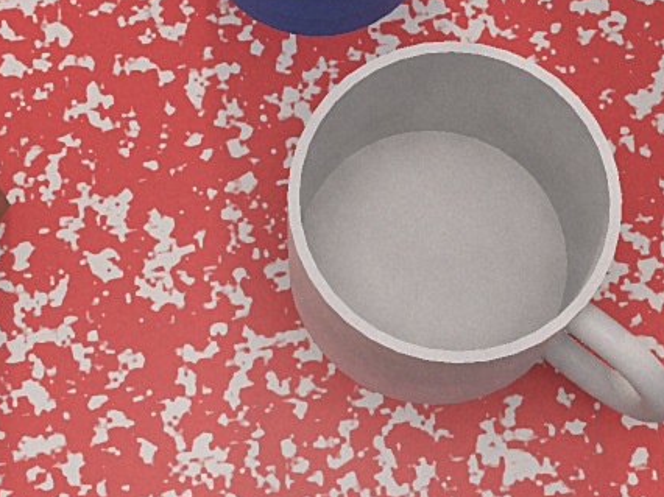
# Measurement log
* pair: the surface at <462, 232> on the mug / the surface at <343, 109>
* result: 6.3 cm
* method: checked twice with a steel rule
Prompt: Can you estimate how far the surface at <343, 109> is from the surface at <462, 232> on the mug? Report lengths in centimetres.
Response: 6.3 centimetres

